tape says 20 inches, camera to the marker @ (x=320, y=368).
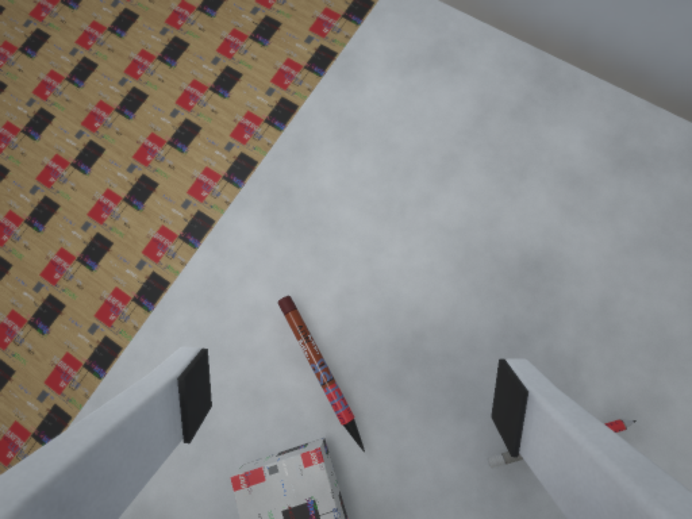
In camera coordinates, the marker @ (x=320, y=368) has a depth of 20 inches.
